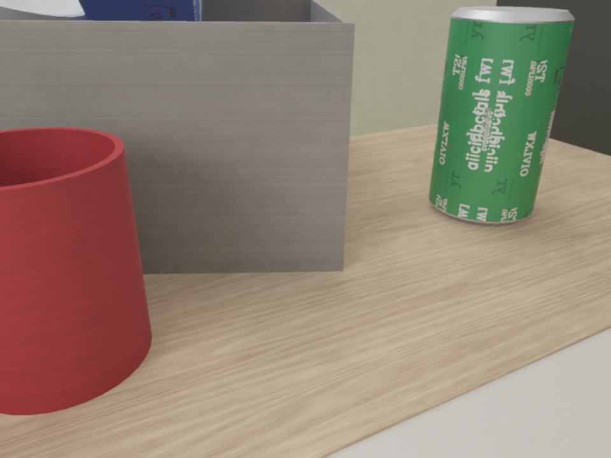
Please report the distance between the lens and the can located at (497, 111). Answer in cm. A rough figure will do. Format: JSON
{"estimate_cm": 29}
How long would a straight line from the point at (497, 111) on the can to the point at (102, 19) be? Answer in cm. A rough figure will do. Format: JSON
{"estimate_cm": 25}
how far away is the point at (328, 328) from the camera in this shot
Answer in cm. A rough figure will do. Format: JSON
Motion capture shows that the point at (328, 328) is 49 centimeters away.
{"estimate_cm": 49}
